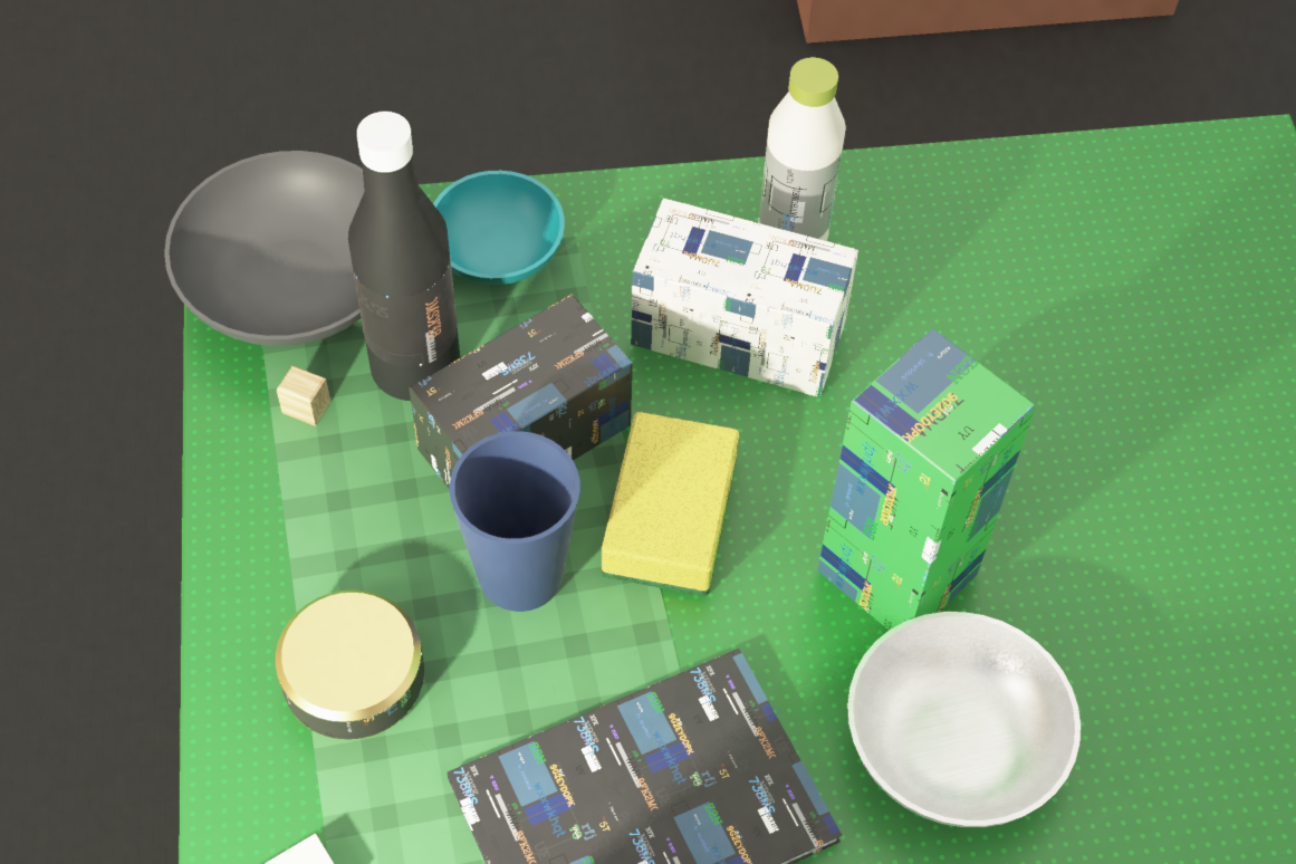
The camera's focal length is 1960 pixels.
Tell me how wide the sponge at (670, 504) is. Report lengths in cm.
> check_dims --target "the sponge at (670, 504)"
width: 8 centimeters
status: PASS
8
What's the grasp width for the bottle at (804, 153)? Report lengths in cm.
5.7
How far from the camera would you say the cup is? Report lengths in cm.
140.9
